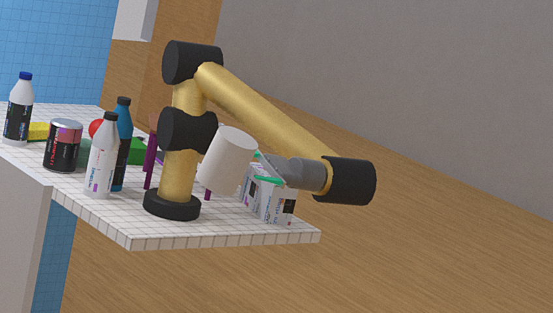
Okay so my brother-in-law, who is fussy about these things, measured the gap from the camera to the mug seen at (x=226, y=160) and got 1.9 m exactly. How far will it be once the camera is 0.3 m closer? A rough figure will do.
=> 1.6 m.
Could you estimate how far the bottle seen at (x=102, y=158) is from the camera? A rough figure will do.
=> 2.2 m.
